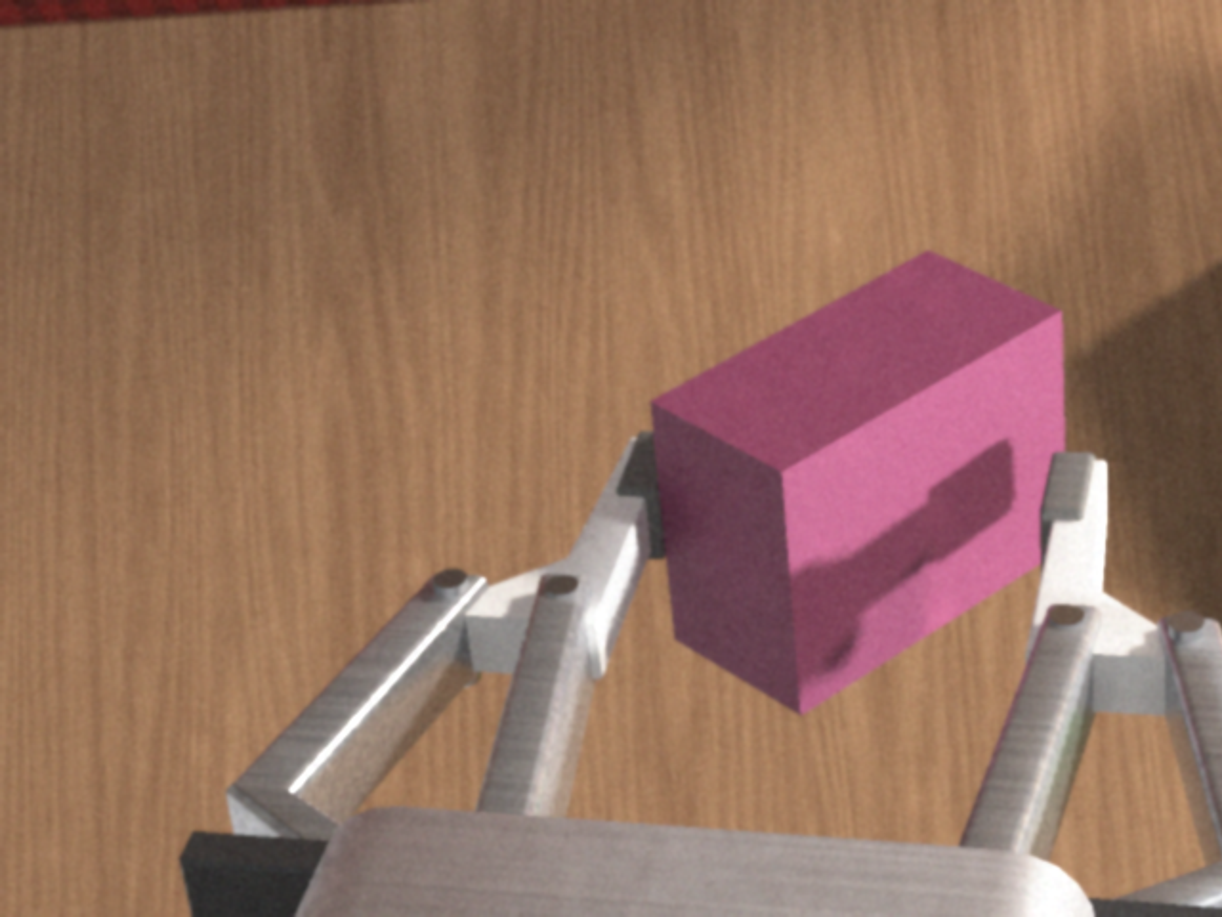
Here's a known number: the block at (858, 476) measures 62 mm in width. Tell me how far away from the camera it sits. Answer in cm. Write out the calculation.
Real size ≈ 6.2 cm (your figure)
Edge pixels: (669, 588), (1063, 373)
Apparent size = √((1063 - 669)² + (588 - 373)²) = 449 px
Focal length ≈ 3310 px
Distance from the camera = focal length · real size / apparent size = 3310 · 6.2 / 449 = 45.7 cm
